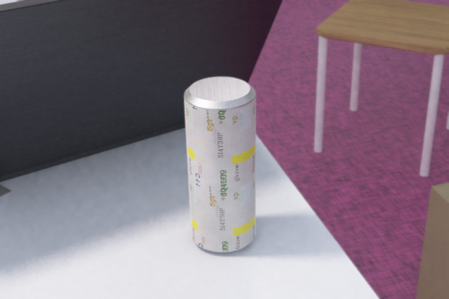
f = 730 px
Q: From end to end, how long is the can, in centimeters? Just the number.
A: 13.9
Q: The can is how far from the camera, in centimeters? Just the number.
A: 53.7
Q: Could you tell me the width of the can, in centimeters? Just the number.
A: 5.2
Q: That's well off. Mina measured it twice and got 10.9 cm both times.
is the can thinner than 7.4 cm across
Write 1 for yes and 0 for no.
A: 0
